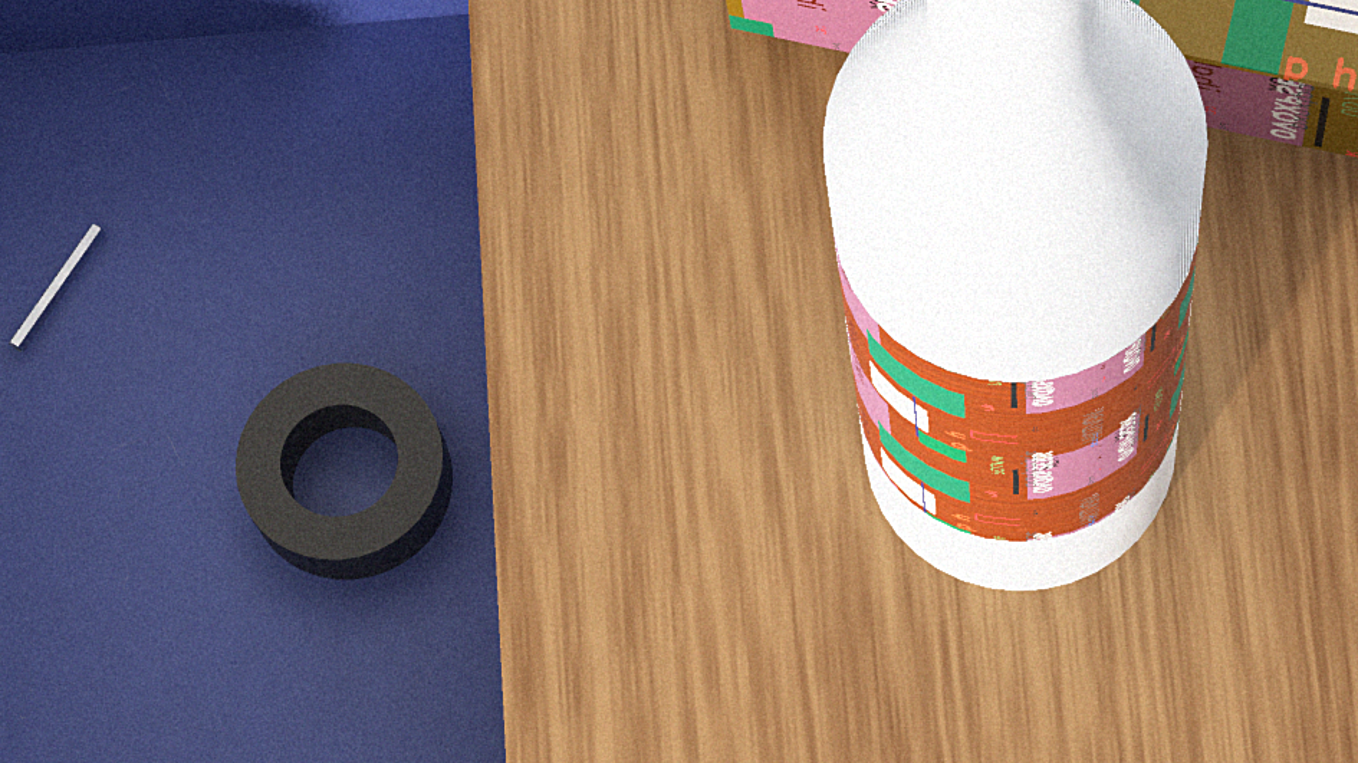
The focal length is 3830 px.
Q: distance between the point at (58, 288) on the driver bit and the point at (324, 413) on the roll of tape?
89 millimeters
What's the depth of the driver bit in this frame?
1068 millimeters
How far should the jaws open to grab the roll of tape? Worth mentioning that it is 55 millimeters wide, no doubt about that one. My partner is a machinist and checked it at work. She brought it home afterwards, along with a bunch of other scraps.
55 millimeters
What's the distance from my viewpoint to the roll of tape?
1039 millimeters
